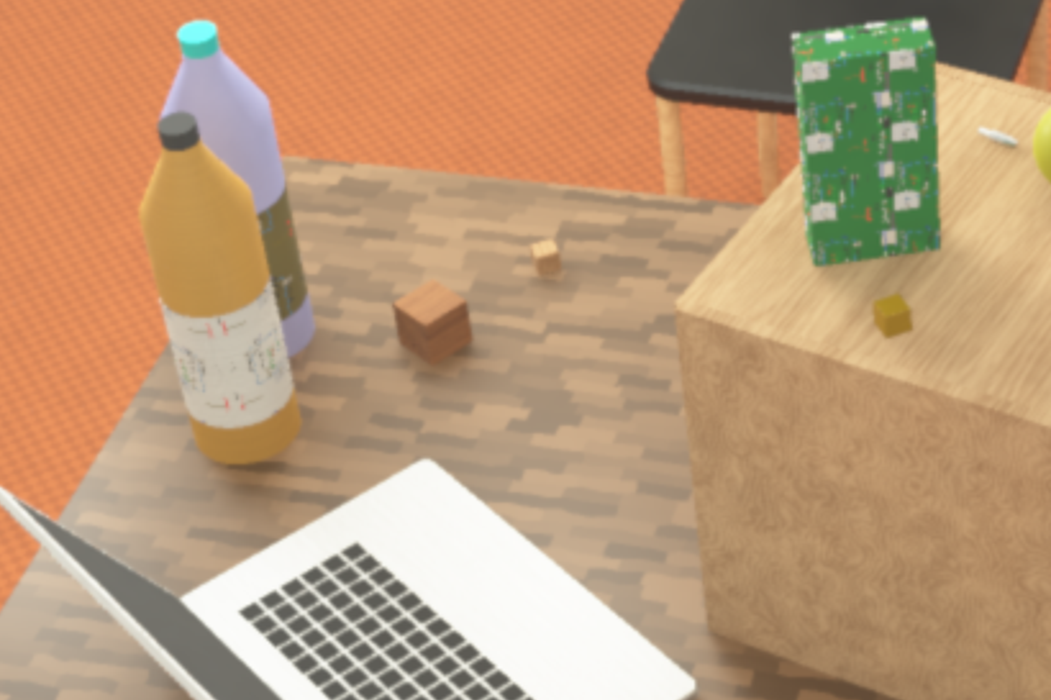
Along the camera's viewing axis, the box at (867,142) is 6.5 ft out.
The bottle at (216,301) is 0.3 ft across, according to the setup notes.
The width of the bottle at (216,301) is 0.3 ft.
